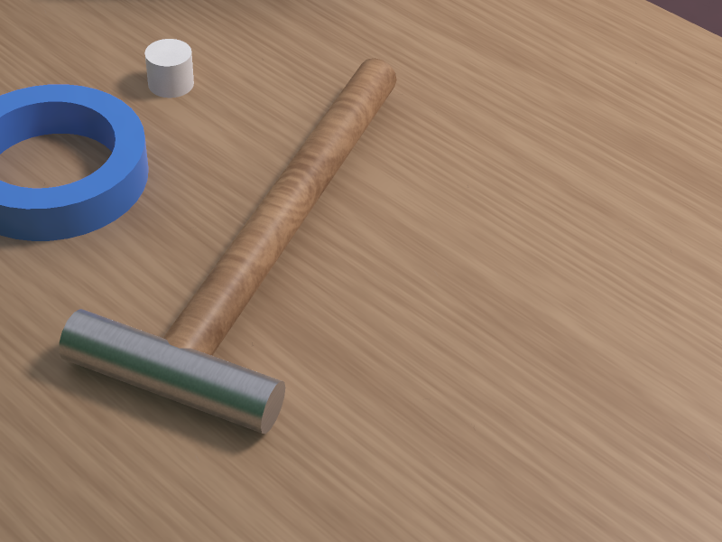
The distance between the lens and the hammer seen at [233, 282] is 644 mm.
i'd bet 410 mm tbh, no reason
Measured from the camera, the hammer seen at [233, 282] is 644 mm away.
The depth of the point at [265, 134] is 765 mm.
